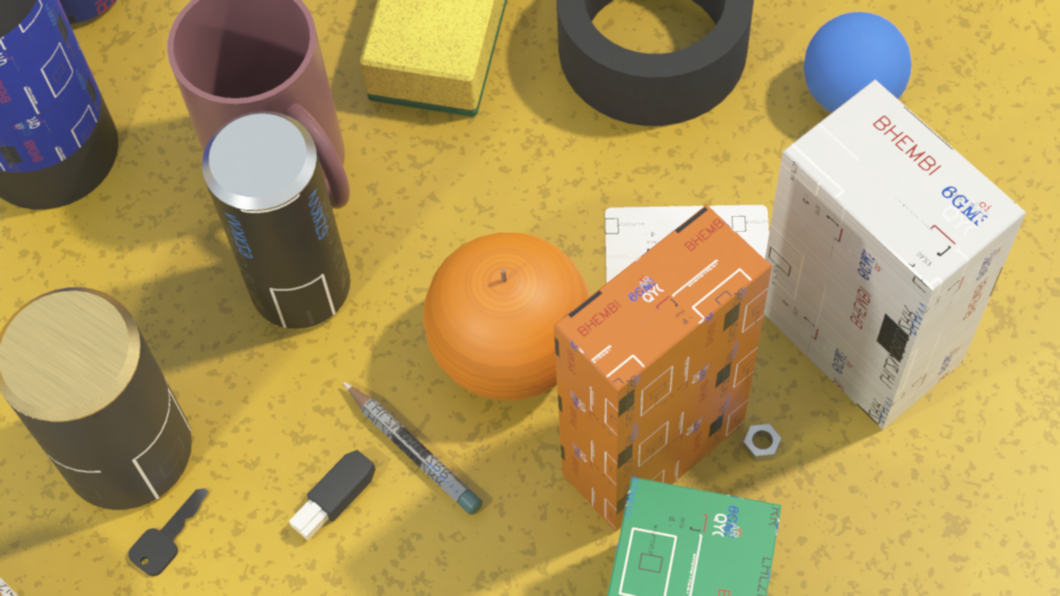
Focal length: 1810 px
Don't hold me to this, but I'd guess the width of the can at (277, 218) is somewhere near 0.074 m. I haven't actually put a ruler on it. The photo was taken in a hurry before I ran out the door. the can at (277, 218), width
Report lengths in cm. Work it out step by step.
Depth ≈ 85.7 cm
Edges: (226, 234), (331, 206)
Apparent size = √((331 - 226)² + (234 - 206)²) = 109 px
Real size = depth · apparent size / focal length = 85.7 · 109 / 1810 = 5.2 cm
